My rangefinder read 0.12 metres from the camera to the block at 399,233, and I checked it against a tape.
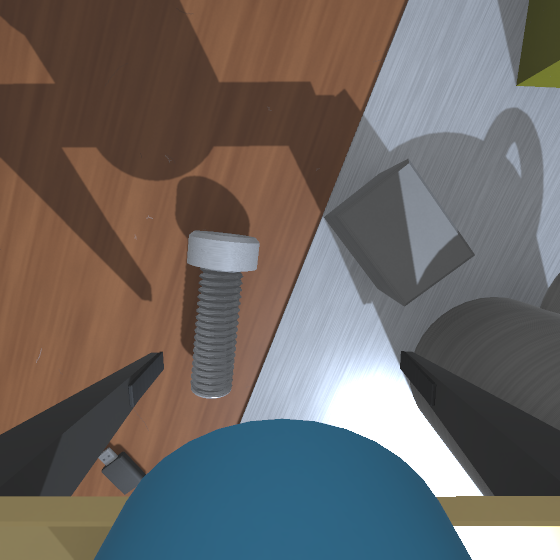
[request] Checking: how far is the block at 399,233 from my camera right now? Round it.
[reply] 0.12 metres.
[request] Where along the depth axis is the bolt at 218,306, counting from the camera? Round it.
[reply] 0.14 metres.
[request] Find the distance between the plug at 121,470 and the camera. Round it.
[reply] 0.18 metres.
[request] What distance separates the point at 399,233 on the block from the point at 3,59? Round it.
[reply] 0.19 metres.
